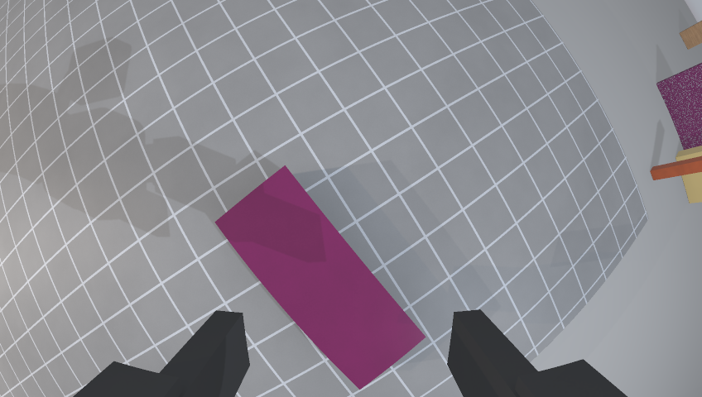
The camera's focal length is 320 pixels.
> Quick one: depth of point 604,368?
39.5 inches
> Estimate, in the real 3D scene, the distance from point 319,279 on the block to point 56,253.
9 inches
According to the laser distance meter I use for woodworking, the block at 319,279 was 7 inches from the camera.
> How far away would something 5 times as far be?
35 inches
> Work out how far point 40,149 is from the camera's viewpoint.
7.4 inches
